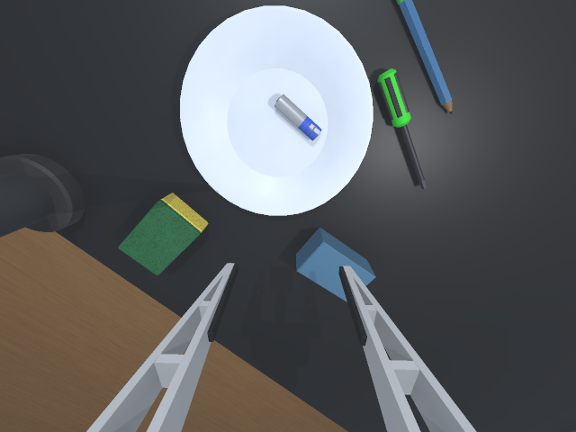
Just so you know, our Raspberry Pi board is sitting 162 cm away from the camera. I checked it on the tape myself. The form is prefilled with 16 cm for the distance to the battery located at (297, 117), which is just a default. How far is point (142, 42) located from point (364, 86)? roughly 21 cm
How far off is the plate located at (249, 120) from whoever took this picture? roughly 23 cm
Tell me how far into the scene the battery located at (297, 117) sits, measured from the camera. roughly 22 cm
